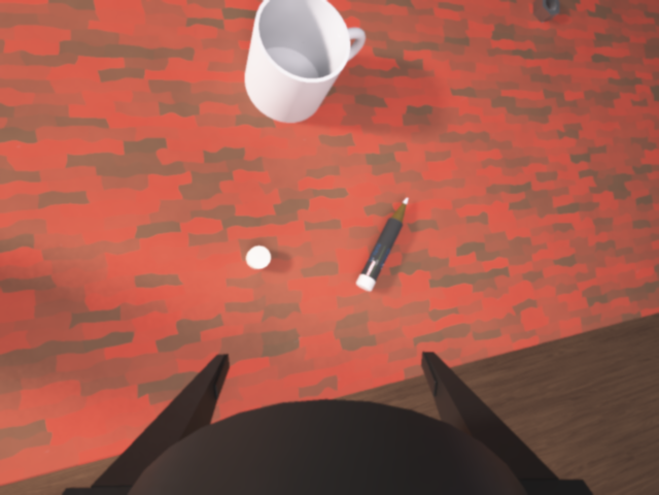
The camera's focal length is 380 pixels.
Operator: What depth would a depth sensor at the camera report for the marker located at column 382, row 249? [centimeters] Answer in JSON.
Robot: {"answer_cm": 41.9}
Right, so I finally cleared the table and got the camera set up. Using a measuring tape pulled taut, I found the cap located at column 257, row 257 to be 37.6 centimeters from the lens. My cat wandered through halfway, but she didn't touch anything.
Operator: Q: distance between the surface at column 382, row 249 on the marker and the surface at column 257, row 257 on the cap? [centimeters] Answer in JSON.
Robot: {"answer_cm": 13.7}
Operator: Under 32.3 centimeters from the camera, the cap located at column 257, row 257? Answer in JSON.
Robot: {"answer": false}
